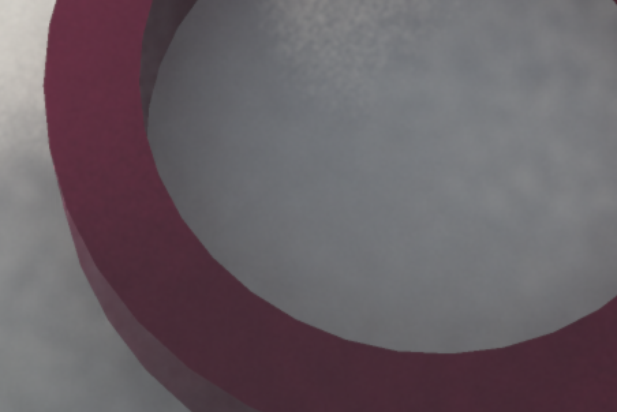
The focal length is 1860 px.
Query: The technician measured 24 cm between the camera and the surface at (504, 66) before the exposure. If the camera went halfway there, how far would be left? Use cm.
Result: 12 cm
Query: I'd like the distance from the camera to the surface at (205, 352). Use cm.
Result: Roughly 20.4 cm
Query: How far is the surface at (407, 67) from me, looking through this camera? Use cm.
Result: Roughly 23.9 cm
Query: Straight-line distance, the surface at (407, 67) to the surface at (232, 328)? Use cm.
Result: Roughly 5.1 cm
